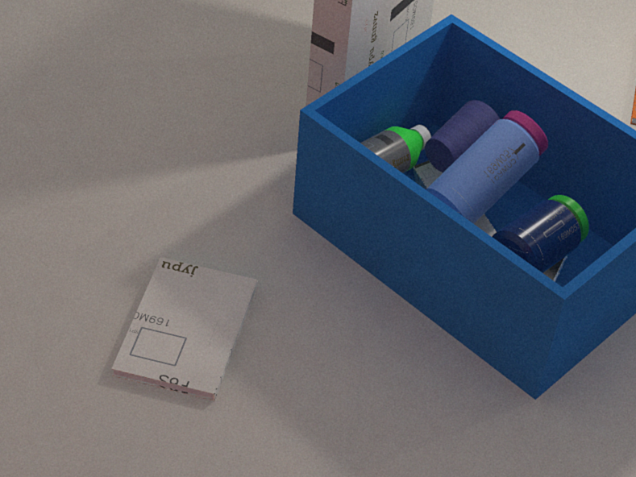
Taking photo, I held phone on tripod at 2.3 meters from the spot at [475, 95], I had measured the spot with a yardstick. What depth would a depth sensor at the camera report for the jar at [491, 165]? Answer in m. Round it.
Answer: 2.1 meters from the camera.
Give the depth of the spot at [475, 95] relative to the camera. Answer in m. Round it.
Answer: The camera is 2.3 meters from the spot at [475, 95].
